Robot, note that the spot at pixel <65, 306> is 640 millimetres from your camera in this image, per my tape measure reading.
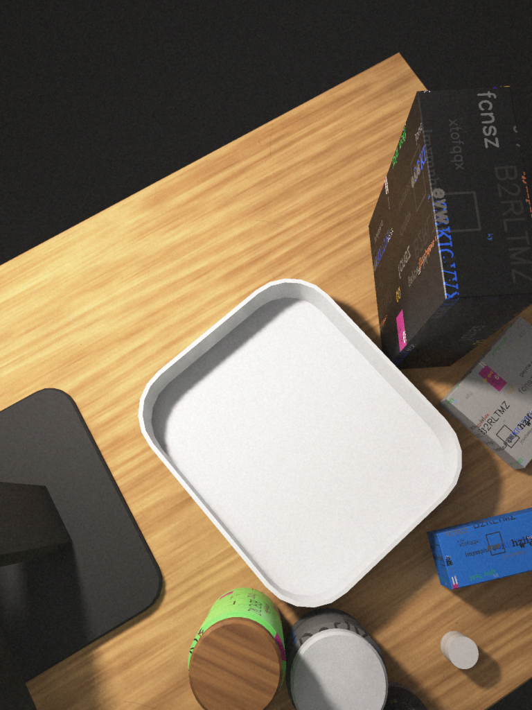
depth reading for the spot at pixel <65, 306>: 640 millimetres
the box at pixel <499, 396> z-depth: 588 millimetres
